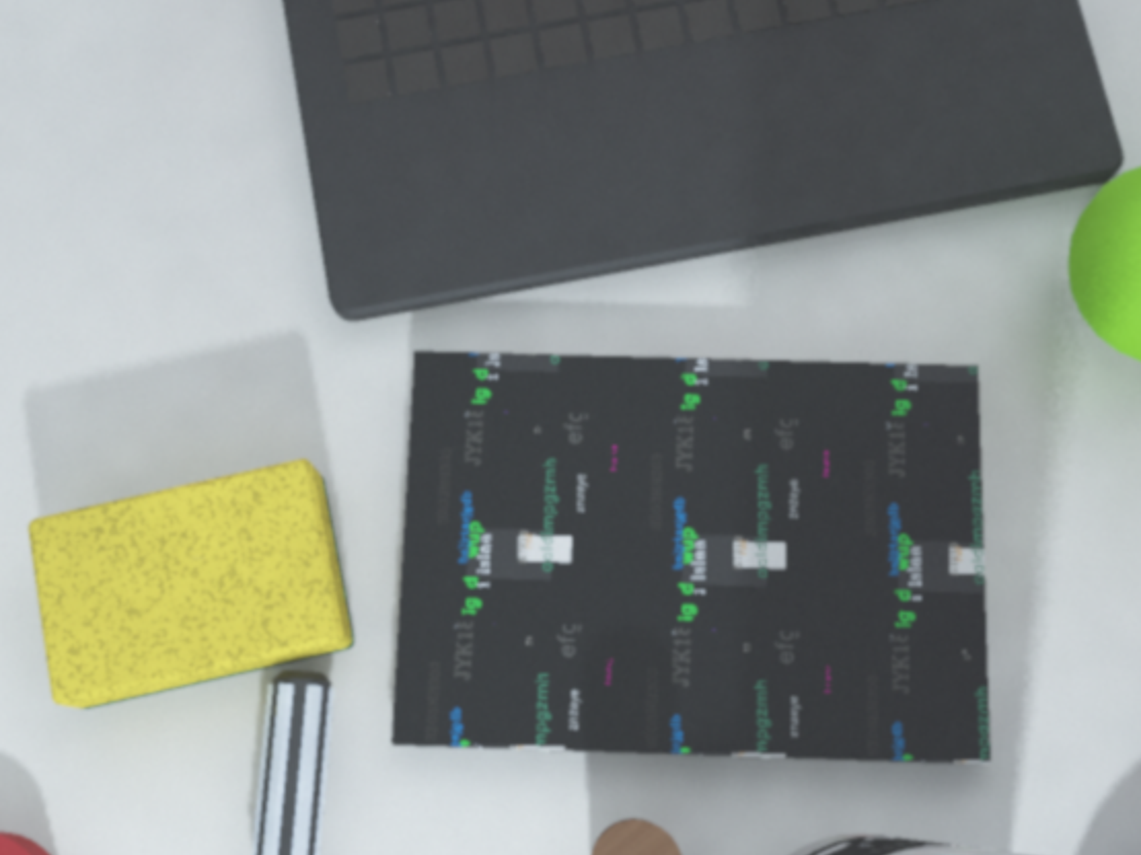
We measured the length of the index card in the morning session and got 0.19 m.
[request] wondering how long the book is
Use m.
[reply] 0.203
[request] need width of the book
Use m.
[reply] 0.14
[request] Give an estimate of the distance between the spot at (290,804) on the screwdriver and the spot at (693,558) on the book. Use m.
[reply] 0.161
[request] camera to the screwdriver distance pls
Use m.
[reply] 0.562
